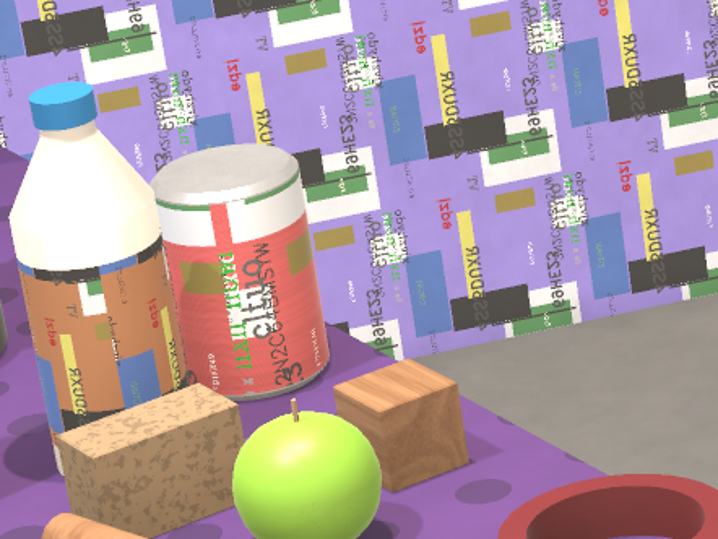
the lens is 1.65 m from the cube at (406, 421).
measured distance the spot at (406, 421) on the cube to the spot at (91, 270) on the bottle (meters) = 0.16
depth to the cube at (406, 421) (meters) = 1.65
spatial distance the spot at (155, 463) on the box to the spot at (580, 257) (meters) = 2.65
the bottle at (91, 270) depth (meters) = 1.67
